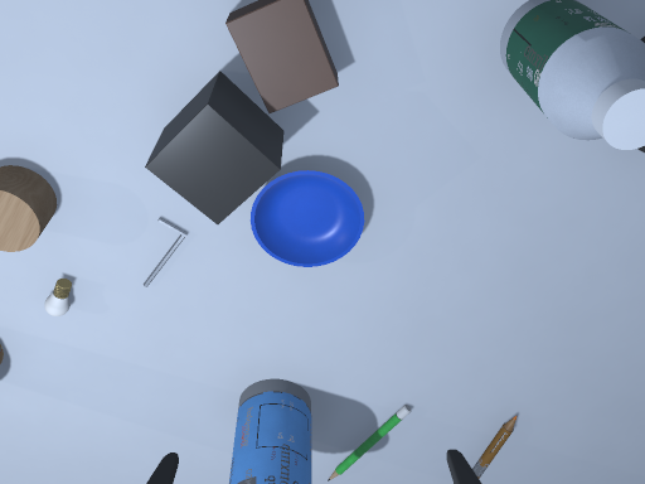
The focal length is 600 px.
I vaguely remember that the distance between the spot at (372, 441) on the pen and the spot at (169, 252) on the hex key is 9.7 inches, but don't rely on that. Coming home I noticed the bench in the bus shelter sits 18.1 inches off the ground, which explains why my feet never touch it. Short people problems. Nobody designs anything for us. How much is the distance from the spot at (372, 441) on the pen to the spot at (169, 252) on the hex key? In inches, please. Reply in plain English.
The spot at (372, 441) on the pen and the spot at (169, 252) on the hex key are 11.2 inches apart.
